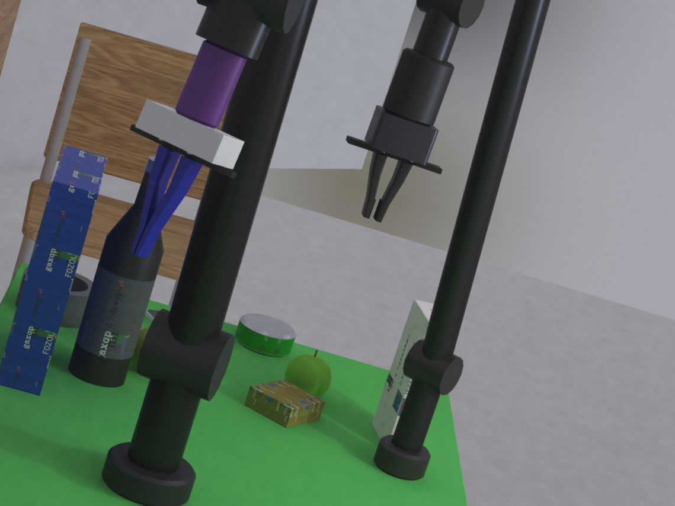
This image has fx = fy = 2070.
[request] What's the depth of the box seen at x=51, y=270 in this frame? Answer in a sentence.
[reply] The box seen at x=51, y=270 sits about 2.52m away.
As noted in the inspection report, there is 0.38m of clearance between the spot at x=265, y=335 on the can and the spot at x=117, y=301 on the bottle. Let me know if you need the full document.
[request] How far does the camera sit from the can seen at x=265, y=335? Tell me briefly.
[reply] 2.95m from the camera.
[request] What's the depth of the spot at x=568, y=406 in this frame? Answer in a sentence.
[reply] That's 6.02m.
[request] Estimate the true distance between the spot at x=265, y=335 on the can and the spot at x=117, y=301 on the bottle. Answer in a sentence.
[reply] It comes to 0.38m.
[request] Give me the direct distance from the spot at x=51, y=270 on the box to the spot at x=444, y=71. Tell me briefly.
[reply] 0.56m
